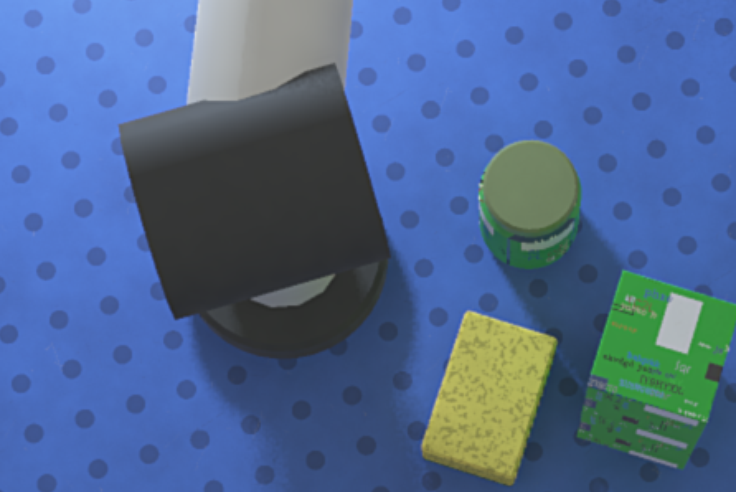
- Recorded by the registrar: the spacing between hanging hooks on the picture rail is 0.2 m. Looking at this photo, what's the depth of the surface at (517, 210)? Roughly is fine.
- 1.7 m
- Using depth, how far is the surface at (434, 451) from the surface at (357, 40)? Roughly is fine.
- 0.3 m
